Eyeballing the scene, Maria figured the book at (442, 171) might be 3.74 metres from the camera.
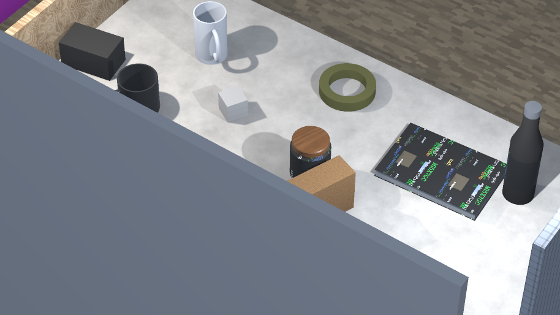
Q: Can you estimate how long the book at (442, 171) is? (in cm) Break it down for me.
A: Distance from the camera ≈ 284.3 cm
Opposite edges: (391, 147), (493, 193)
Apparent span = sqrt((493 - 391)^2 + (193 - 147)^2) = 112 px
Focal length ≈ 1500 px
Physical span = distance from the camera * apparent span / focal length = 284.3 * 112 / 1500 = 21.2 cm
